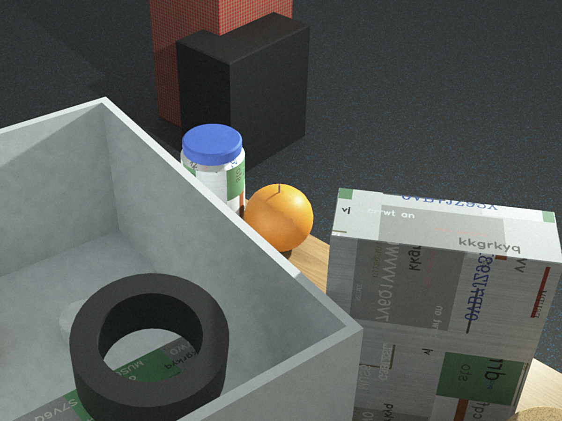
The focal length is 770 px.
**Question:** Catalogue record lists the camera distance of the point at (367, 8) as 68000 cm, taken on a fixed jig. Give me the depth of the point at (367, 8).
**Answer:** About 315.1 cm, going by the photo. Is 68000 cm a typo?

